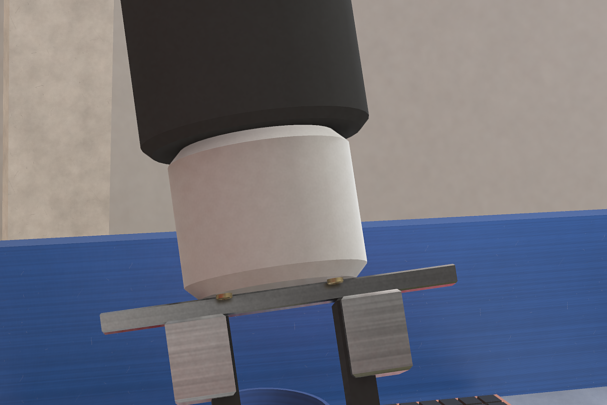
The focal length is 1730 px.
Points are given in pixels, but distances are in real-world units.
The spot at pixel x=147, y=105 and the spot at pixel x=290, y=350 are 0.99 m apart.
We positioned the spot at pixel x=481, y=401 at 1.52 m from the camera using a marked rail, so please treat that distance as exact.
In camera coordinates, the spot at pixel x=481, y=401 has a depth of 1.52 m.
